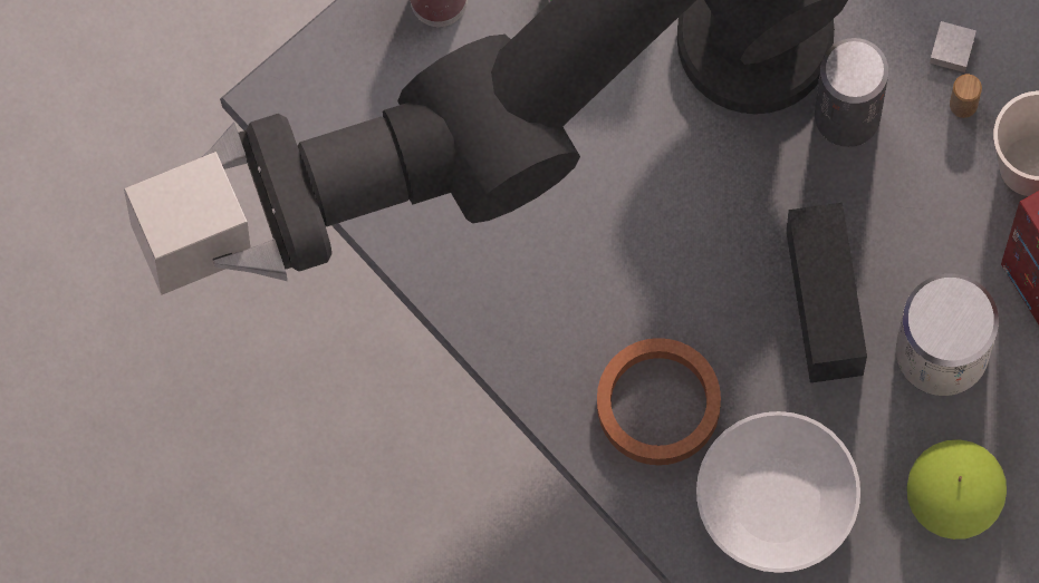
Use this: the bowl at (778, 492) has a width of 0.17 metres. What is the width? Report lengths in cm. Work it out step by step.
Physical size ~ 17.0 cm (your figure)
There's nothing to calculate: the width is 17.0 cm.
